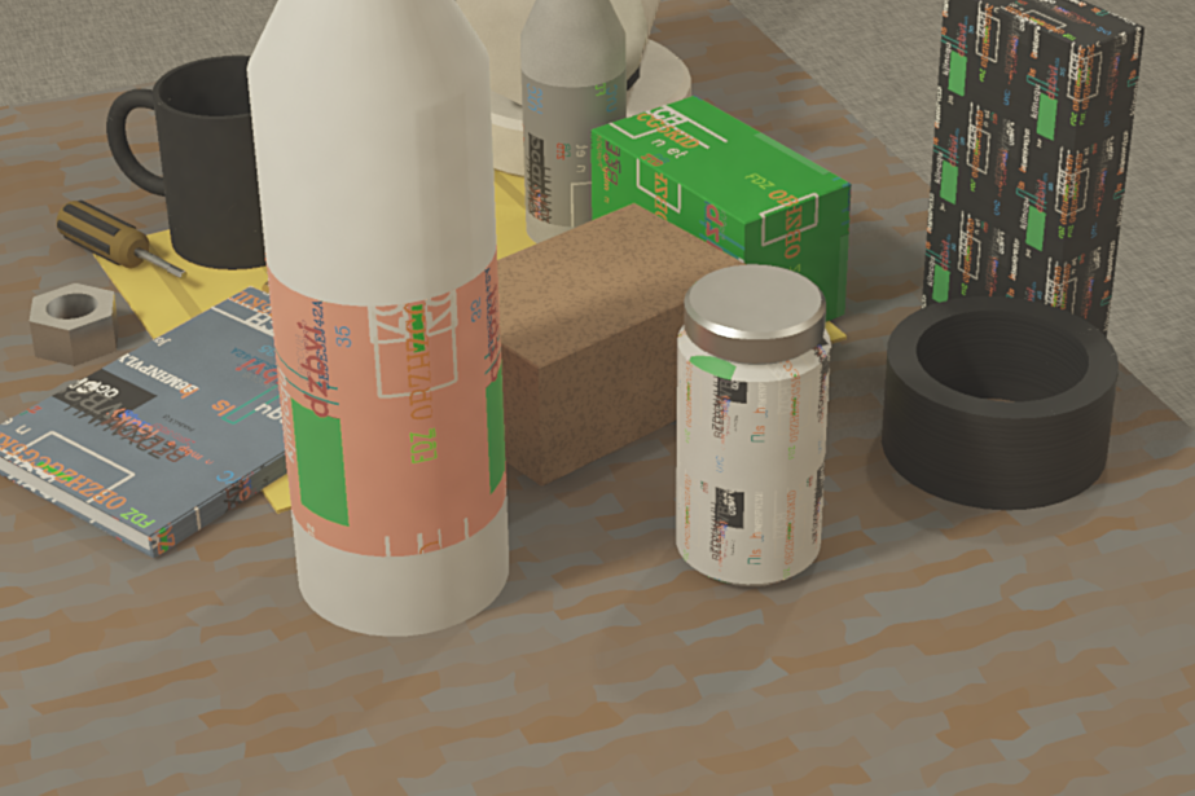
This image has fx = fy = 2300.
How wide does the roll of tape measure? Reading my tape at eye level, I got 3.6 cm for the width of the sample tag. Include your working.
Depth ≈ 100.1 cm
Edges: (885, 395), (1112, 410)
Apparent size = √((1112 - 885)² + (410 - 395)²) = 227 px
Physical size = depth · apparent size / focal length = 100.1 · 227 / 2300 = 9.9 cm
